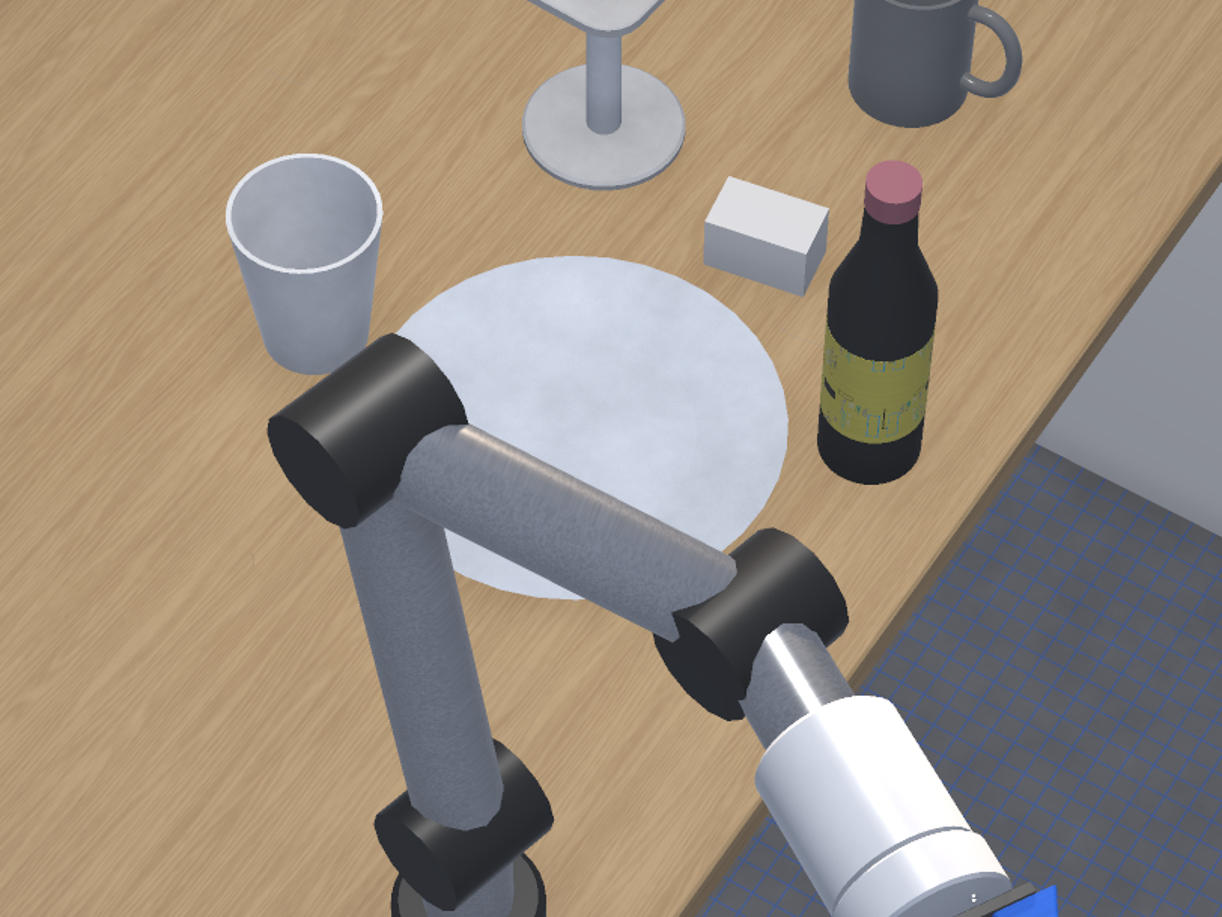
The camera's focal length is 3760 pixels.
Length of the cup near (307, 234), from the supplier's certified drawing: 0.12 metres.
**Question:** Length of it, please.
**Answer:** That's given as 0.12 metres.

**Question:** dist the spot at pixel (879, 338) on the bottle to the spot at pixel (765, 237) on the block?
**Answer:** 0.17 metres

